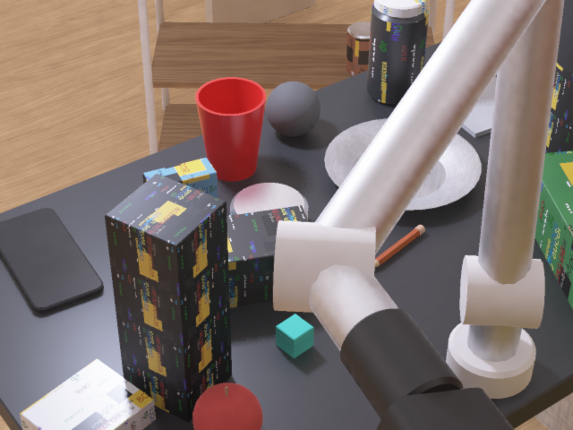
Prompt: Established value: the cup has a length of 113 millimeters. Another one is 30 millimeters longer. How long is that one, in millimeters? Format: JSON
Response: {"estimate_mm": 143}

